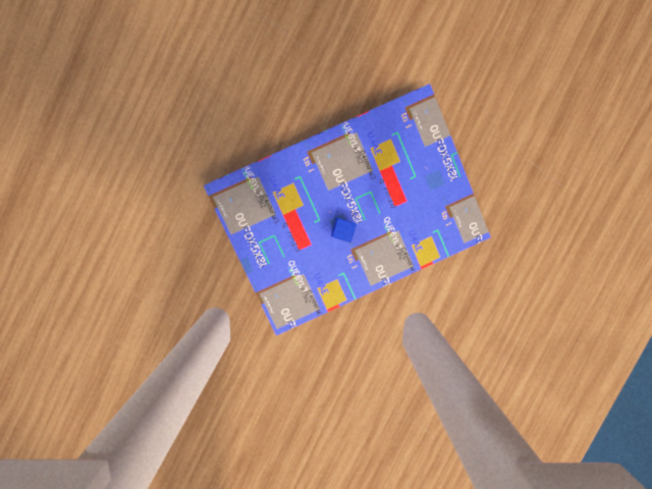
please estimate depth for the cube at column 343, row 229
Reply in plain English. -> The camera depth at the cube at column 343, row 229 is 22.3 centimetres.
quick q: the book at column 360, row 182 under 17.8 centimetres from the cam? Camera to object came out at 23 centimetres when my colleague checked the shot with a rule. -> no
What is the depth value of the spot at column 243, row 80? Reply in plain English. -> The distance between the lens and the spot at column 243, row 80 is 24.2 centimetres.
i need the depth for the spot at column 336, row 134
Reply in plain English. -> The camera is separated from the spot at column 336, row 134 by 22.6 centimetres.
